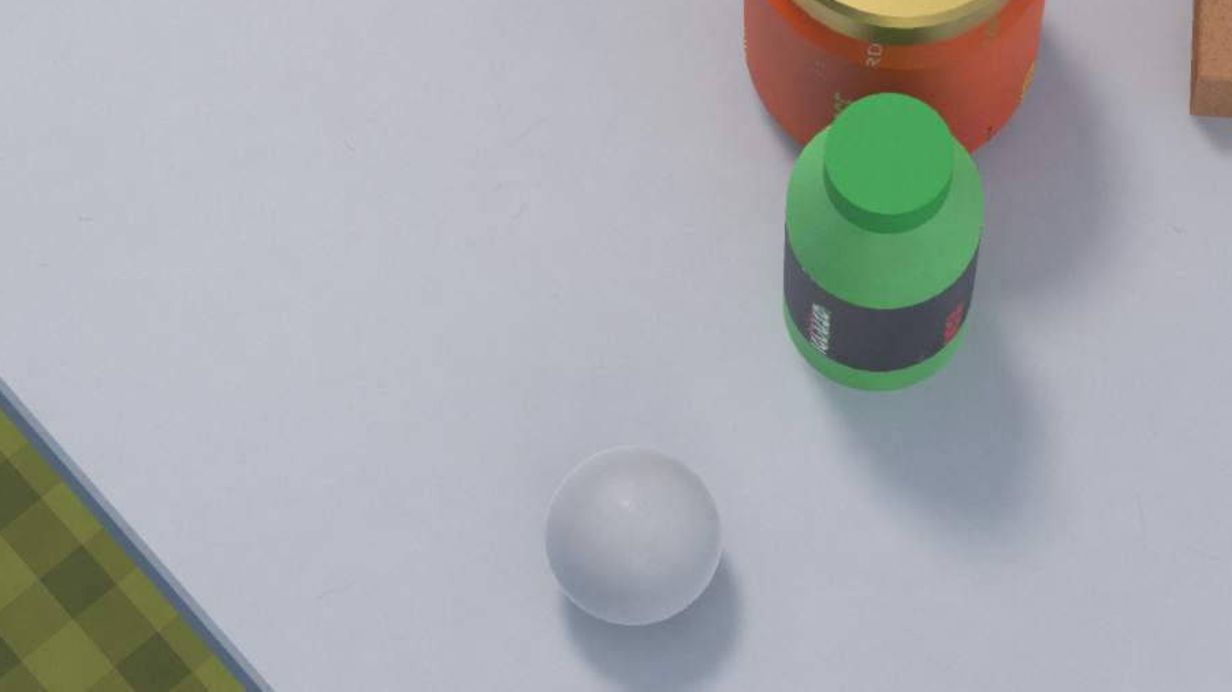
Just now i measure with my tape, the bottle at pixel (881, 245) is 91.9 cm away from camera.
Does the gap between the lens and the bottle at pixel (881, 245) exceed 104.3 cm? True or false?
False
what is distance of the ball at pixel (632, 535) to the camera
93.1 cm
